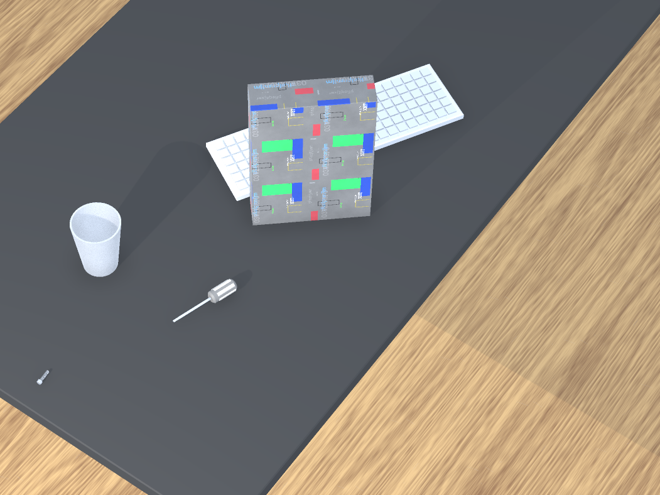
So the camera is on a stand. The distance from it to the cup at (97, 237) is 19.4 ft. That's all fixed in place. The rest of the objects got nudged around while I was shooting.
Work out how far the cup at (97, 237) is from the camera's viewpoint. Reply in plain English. 19.4 ft, as you mentioned.
